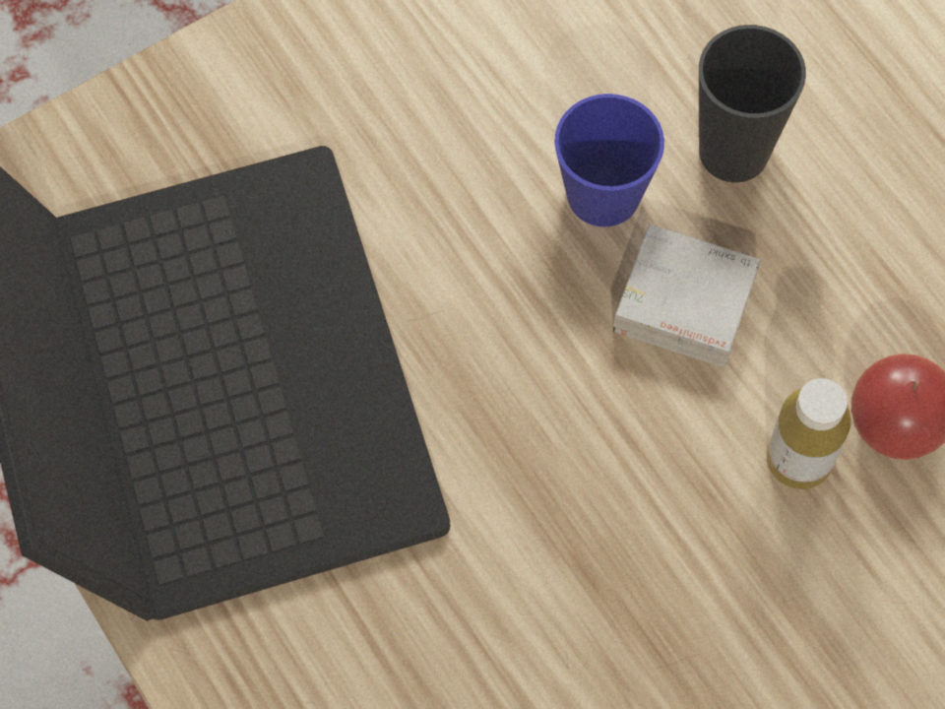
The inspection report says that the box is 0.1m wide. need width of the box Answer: 0.1m
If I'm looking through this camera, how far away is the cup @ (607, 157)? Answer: 1.81m
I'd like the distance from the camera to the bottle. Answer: 1.61m
